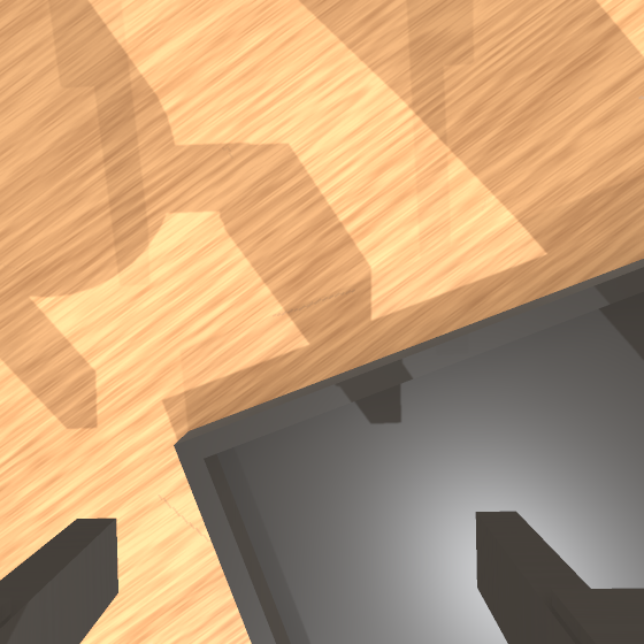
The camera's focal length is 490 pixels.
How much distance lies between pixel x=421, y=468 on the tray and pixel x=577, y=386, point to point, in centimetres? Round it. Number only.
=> 7
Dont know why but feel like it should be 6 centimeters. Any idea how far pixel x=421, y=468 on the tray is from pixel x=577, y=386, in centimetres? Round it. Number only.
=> 7
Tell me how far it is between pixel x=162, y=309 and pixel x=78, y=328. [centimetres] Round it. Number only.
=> 3
